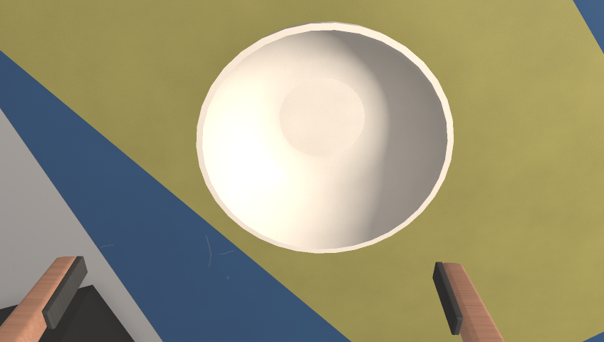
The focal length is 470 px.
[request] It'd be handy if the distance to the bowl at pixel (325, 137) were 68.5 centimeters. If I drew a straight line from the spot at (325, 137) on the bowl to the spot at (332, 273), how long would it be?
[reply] 10.8 centimeters.
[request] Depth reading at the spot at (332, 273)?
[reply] 33.2 centimeters.
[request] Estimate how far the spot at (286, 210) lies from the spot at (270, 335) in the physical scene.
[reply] 13.9 centimeters.
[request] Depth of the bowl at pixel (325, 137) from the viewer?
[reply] 27.5 centimeters.
